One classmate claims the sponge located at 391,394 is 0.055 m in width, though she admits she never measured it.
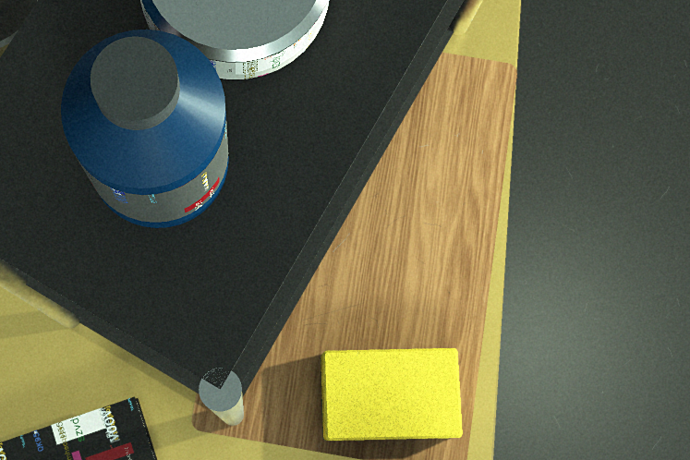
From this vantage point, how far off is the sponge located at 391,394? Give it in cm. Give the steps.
Actual span ≈ 7.1 cm
Edges: (390, 349), (392, 438)
Apparent span = √((392 − 390)² + (438 − 349)²) = 89 px
Focal length ≈ 1240 px
Depth = focal length × actual span ÷ apparent span = 1240 × 7.1 ÷ 89 = 98.9 cm
